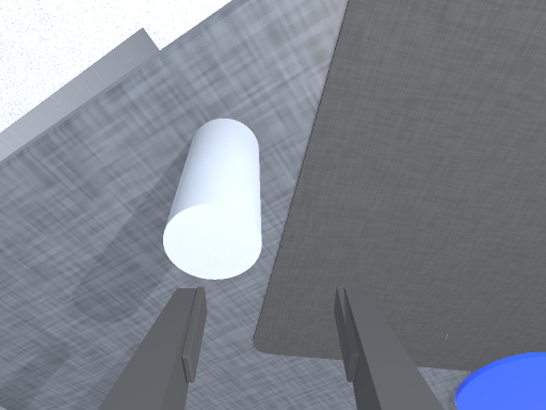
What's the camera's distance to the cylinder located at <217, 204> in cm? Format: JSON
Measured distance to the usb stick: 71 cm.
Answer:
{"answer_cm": 12}
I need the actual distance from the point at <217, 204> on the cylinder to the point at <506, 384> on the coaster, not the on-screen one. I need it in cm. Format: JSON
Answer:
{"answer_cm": 33}
